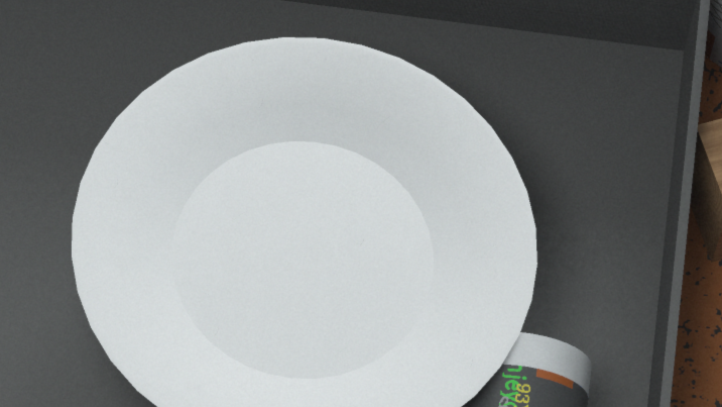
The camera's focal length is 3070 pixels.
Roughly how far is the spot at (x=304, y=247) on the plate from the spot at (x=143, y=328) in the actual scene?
0.08 metres.
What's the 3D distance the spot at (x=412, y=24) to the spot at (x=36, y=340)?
0.23 metres.
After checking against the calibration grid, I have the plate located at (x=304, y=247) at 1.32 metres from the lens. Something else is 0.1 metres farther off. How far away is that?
1.42 metres.
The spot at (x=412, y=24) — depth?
1.42 metres.
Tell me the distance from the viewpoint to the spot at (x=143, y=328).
1.29 metres.
